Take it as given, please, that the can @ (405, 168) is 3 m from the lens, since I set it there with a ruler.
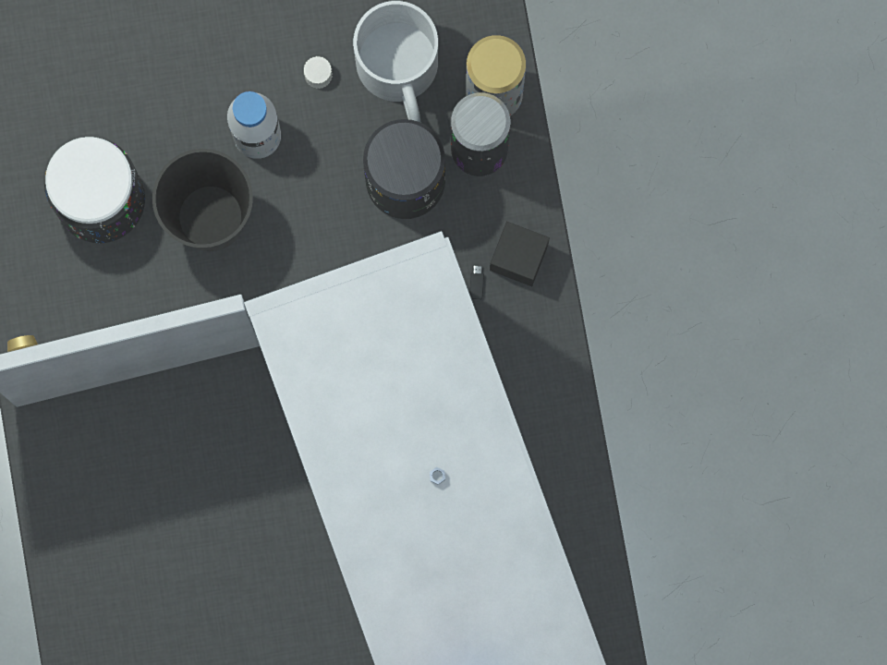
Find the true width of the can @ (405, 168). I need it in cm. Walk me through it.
Depth = 300.0 cm (as stated)
Opposite edges: (364, 169), (444, 169)
Apparent span = 444 - 364 = 80 px
Focal length: about 3320 px
Actual span = depth * apparent span / focal length = 300.0 * 80 / 3320 = 7.2 cm
